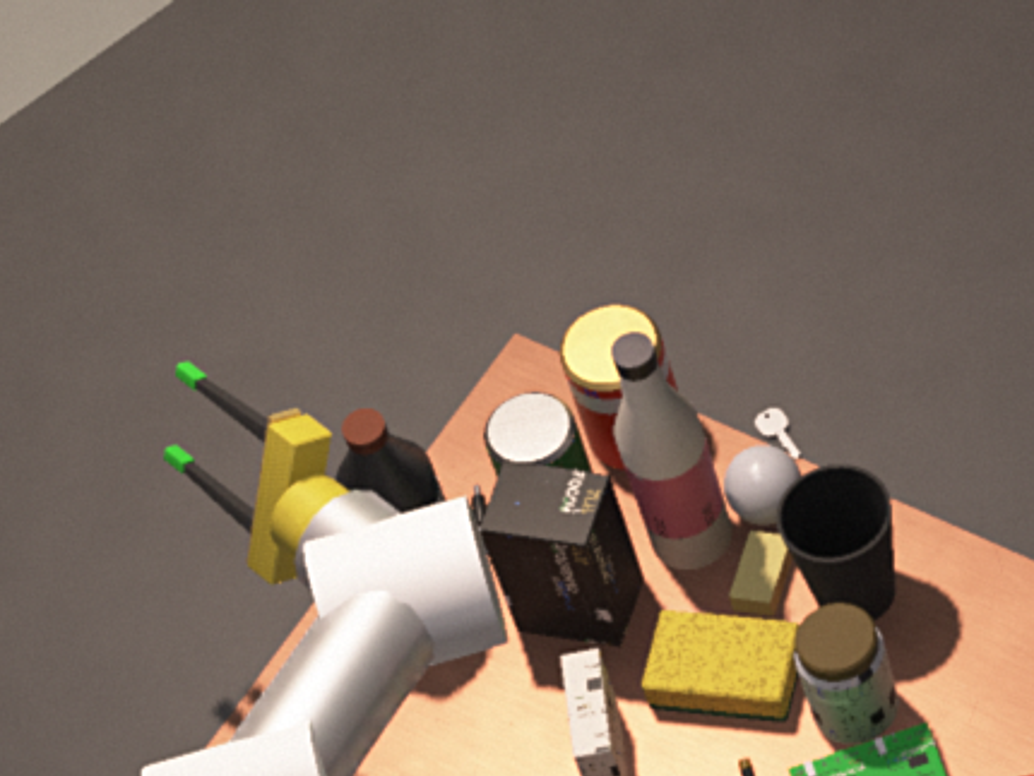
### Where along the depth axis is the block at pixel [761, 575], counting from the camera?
3.94 meters

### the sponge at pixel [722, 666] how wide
0.07 meters

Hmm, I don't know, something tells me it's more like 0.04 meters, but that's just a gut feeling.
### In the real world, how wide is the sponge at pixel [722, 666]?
0.07 meters

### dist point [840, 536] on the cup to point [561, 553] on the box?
0.21 meters

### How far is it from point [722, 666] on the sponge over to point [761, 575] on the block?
0.09 meters

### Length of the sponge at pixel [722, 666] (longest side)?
0.11 meters

